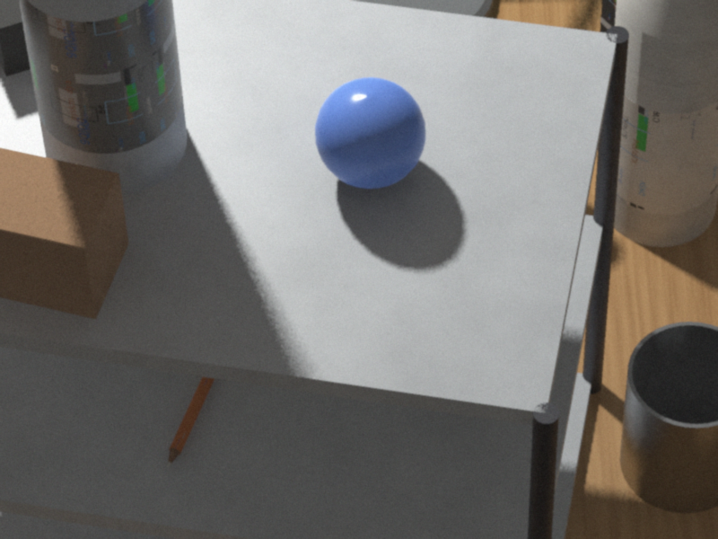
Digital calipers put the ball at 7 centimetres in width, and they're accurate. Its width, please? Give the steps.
Physical size = 7.0 cm (your figure)
Answer: 7.0 cm
